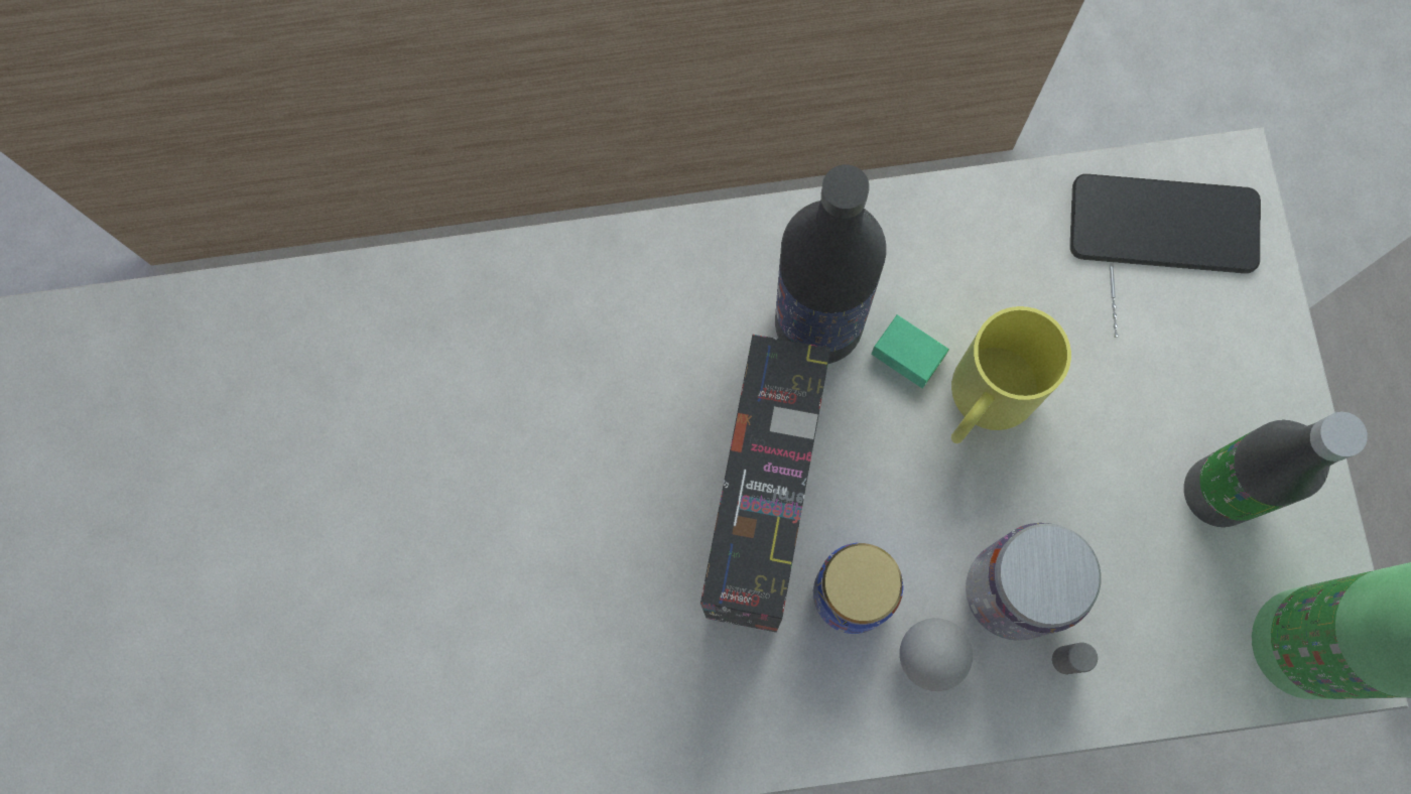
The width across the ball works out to 55 mm.
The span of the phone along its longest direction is 160 mm.
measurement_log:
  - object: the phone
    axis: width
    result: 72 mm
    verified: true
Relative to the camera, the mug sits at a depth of 1028 mm.
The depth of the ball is 932 mm.
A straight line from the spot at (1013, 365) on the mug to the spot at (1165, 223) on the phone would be 169 mm long.
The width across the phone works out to 72 mm.
